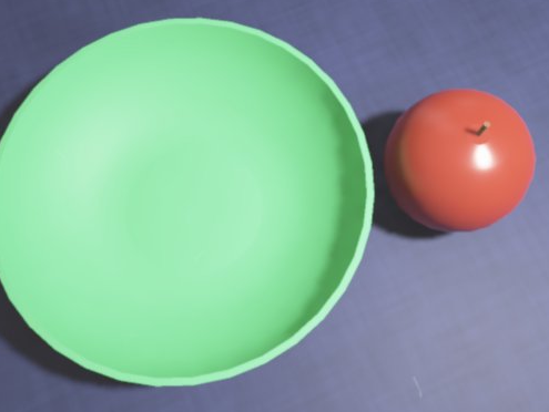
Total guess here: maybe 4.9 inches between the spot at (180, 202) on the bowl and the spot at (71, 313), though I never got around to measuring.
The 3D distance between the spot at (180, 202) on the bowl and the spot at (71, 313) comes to 3.1 inches.
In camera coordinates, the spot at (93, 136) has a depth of 11.6 inches.
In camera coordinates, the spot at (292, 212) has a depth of 11.4 inches.
